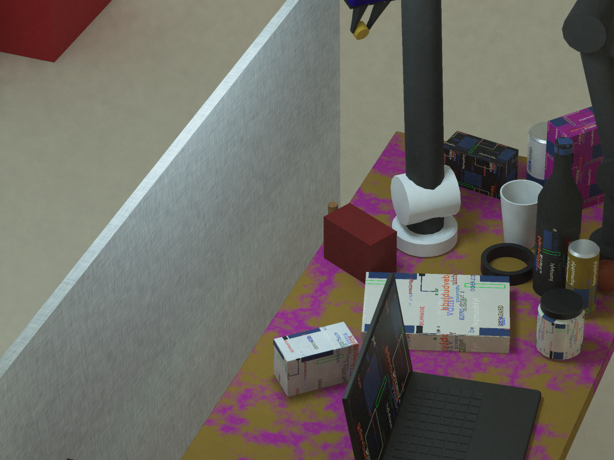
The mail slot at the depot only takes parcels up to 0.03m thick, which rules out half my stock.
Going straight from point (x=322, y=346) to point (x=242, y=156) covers 0.42m.
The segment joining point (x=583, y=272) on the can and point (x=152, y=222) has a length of 0.75m.
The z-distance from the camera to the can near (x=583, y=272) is 3.8m.
